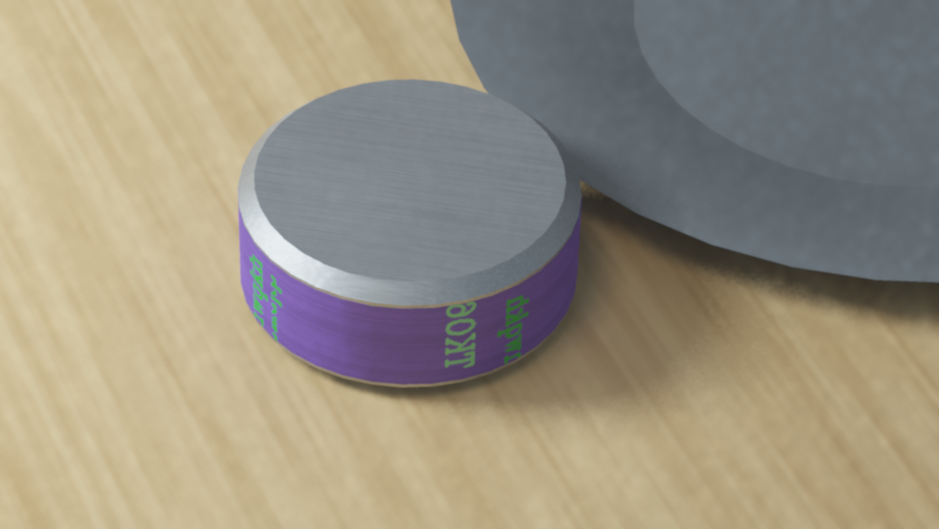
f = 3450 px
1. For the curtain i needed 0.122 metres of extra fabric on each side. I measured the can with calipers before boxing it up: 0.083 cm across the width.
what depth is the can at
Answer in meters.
0.834 metres.
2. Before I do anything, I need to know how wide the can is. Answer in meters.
It looks closer to 0.083 metres, so I'd double-check that 0.083 cm.
